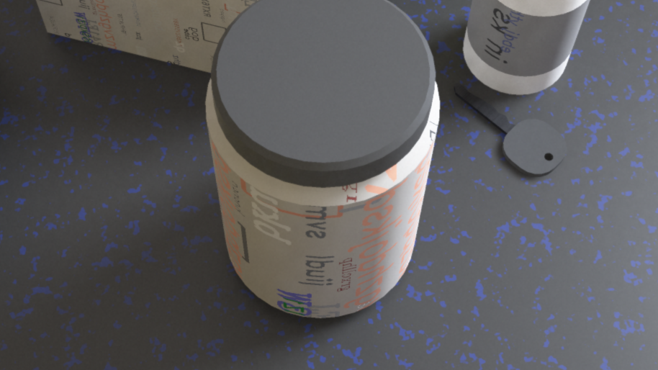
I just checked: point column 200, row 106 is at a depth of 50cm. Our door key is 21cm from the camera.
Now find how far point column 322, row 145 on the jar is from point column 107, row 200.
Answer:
16.1cm
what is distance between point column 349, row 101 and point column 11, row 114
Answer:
I get 20.6cm.
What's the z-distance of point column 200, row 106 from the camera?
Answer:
That's 50cm.
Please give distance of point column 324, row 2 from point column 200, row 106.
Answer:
I get 14.2cm.
